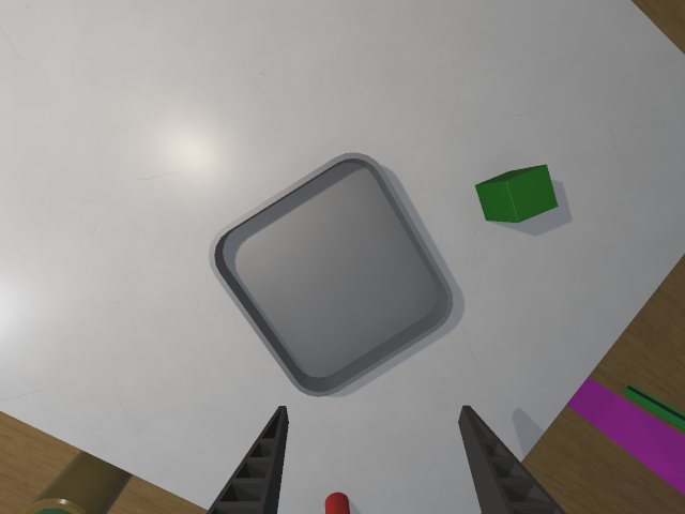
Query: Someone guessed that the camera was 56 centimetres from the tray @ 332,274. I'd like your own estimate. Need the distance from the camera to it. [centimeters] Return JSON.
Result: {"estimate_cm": 41.4}
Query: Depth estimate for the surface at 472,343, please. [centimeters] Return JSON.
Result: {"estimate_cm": 45.1}
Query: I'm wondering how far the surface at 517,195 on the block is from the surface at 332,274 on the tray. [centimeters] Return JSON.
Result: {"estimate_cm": 23.2}
